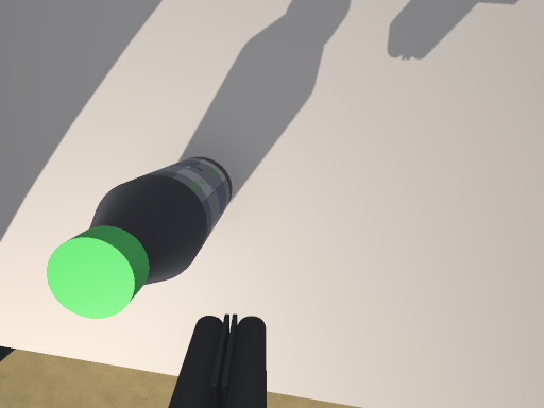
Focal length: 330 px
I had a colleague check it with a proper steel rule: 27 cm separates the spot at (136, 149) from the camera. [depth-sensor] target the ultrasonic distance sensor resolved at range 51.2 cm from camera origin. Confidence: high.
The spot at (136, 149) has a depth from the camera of 27 cm.
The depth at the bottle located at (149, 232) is 13.5 cm.
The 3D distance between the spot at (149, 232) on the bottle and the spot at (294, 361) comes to 23.7 cm.
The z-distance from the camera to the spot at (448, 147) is 26.5 cm.
